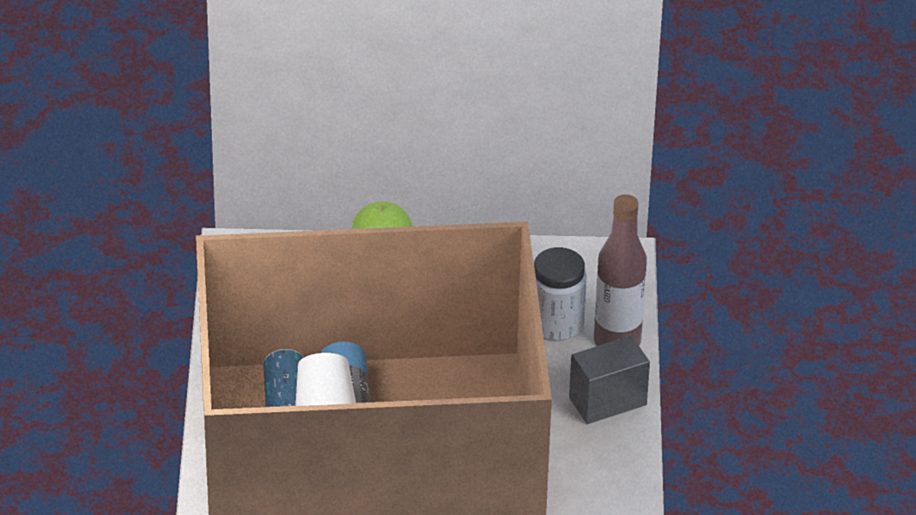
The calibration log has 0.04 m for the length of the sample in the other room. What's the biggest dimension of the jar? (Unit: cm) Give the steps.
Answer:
Depth ~ 486.6 cm
Opposite edges: (557, 247), (569, 338)
Apparent span = sqrt((569 - 557)**2 + (338 - 247)**2) = 92 px
Focal length ~ 3920 px
Physical span = depth * apparent span / focal length = 486.6 * 92 / 3920 = 11.4 cm
